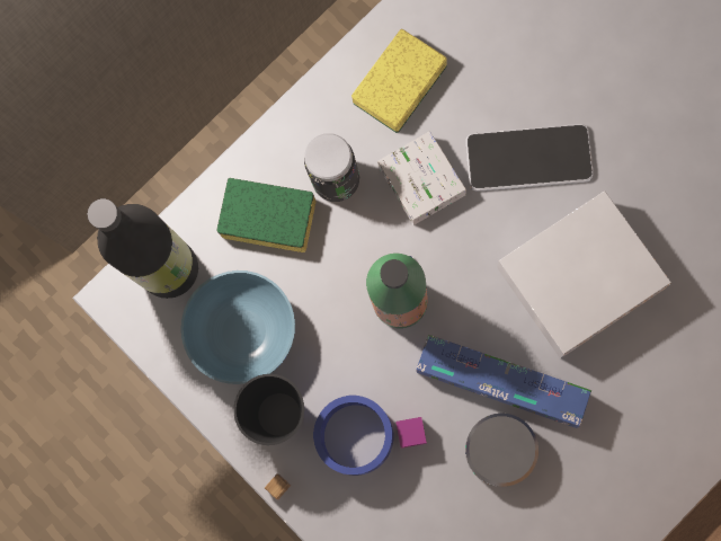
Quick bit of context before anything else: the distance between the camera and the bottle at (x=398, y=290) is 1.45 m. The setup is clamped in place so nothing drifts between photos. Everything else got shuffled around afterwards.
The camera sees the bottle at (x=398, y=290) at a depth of 1.45 m.
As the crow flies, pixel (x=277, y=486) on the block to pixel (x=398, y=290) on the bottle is 0.33 m.
